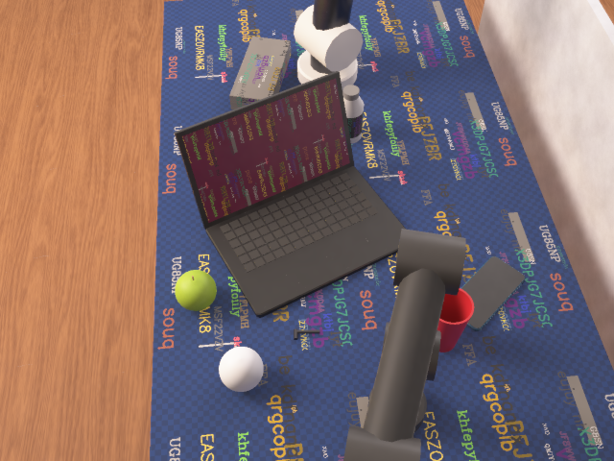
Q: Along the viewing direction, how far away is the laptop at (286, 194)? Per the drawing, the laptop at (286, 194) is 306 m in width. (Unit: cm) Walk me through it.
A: 306 m can't be right, so I'll go by the picture.
Physical size ≈ 30.6 cm
Opposite edges: (206, 229), (354, 166)
Apparent size = √((354 - 206)² + (229 - 166)²) = 161 px
Focal length ≈ 710 px
Depth = focal length · physical size / apparent size = 710 · 30.6 / 161 = 134.9 cm
